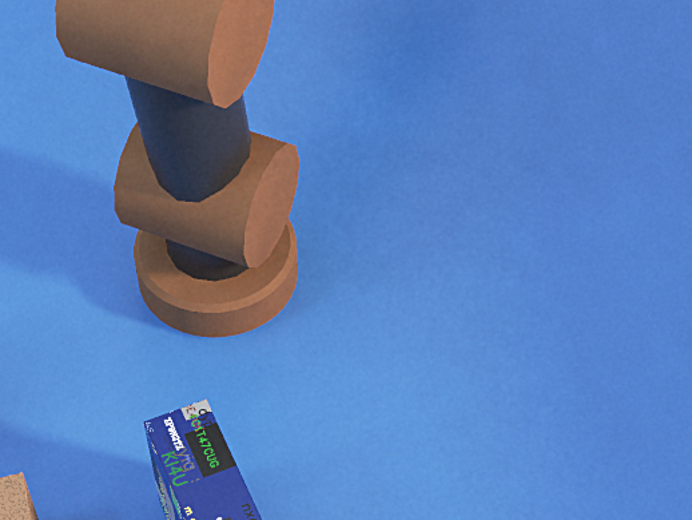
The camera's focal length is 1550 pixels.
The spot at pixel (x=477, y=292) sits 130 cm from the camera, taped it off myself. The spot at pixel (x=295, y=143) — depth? ~140.4 cm
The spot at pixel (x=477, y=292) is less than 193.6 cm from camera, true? yes
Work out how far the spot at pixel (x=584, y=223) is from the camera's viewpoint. ~134.5 cm
